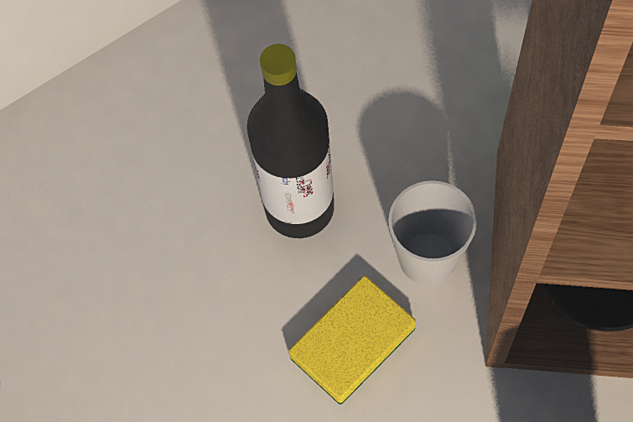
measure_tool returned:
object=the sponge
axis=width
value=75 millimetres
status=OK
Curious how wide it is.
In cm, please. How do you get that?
Actual span: about 7.5 cm (as stated)
Answer: 7.5 cm
